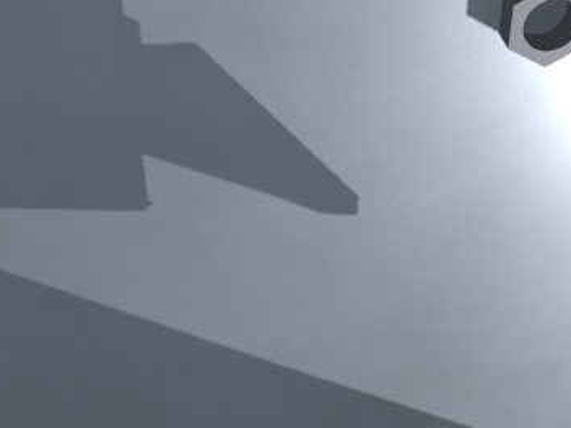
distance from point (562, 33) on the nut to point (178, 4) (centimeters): 6
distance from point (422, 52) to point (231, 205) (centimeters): 5
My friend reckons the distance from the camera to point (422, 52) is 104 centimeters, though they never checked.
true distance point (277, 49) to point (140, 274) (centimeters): 6
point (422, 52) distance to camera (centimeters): 13
